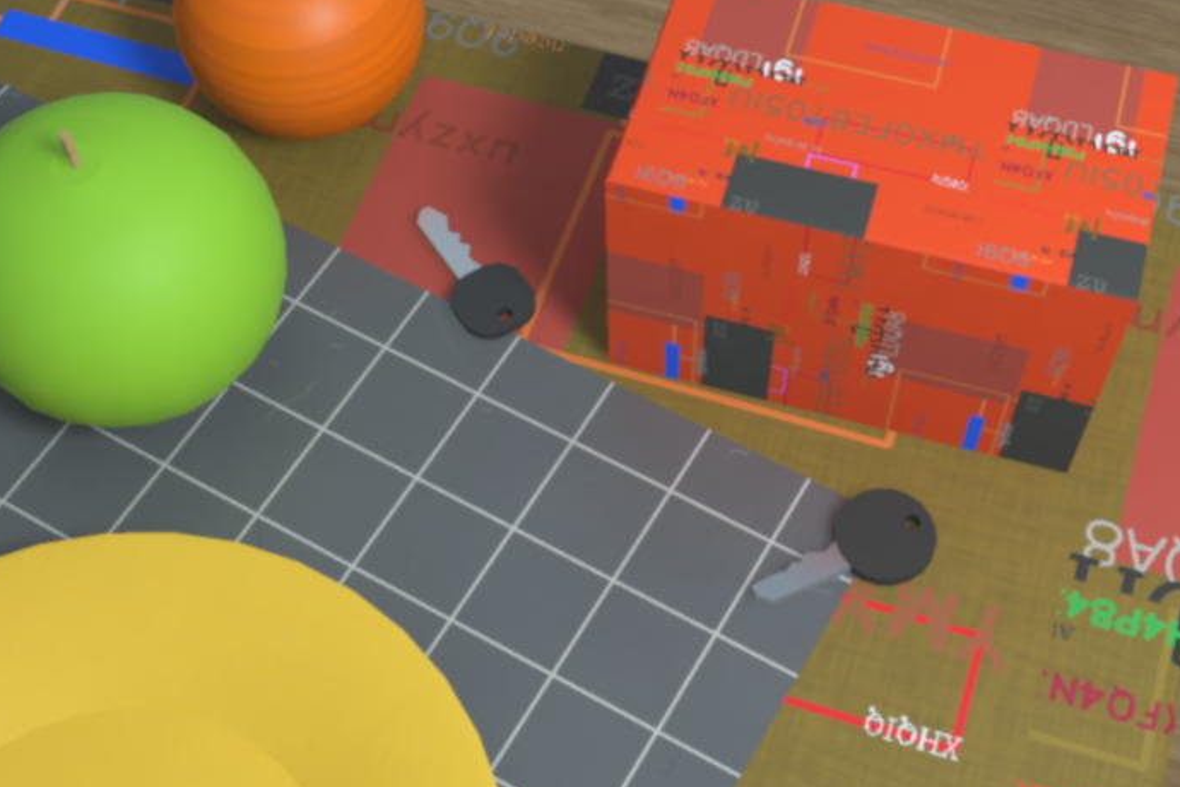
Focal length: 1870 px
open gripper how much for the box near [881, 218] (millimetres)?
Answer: 120 mm
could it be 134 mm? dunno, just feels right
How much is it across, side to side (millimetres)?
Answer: 120 mm
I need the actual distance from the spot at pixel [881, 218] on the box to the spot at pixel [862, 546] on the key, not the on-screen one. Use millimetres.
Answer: 86 mm
